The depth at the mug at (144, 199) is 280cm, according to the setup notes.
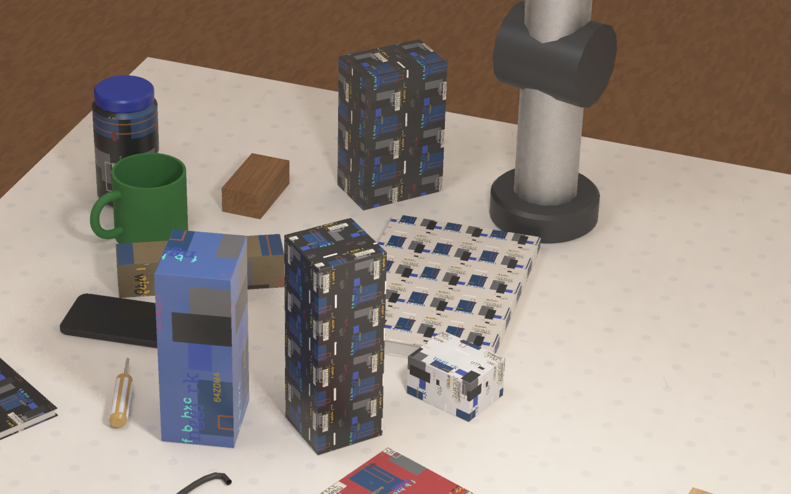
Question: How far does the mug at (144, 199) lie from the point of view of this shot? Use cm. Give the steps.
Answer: Distance: about 280.0 cm (your figure)
Answer: 280.0 cm
